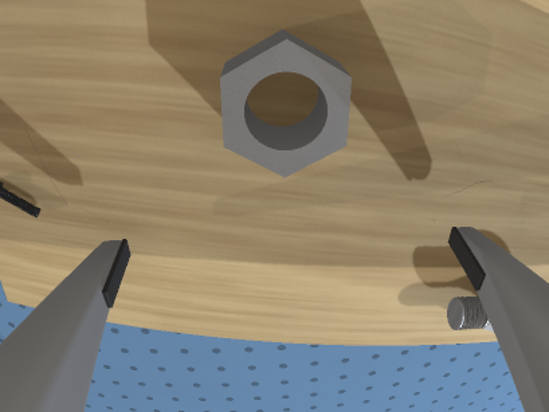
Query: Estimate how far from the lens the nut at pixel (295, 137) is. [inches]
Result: around 4.4 inches
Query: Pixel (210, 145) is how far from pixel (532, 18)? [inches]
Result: around 4.3 inches
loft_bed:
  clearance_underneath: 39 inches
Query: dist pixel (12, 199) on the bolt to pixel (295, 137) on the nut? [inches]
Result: around 4 inches
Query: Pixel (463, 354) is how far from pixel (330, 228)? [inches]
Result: around 4.6 inches
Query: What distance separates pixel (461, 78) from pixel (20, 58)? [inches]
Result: around 5.3 inches
